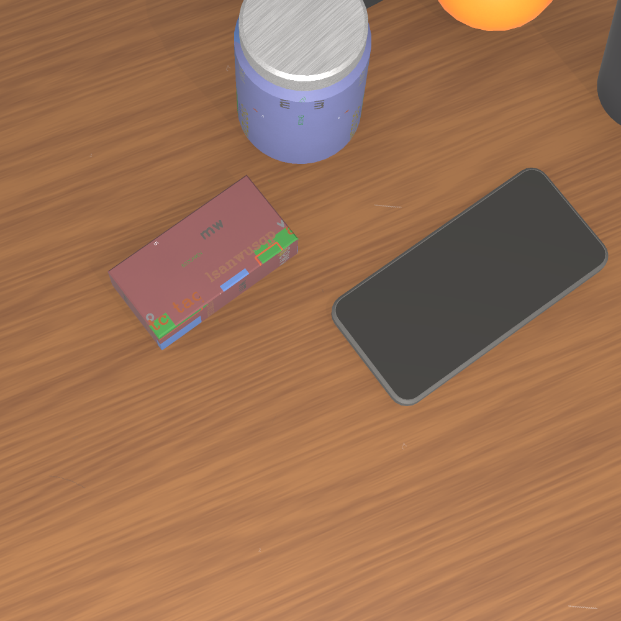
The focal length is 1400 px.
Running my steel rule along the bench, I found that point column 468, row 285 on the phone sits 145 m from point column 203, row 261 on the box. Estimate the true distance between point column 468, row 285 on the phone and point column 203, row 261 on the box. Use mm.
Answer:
That 145 m doesn't fit this picture. I'd estimate 145 millimetres.
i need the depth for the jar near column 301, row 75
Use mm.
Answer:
approximately 690 millimetres
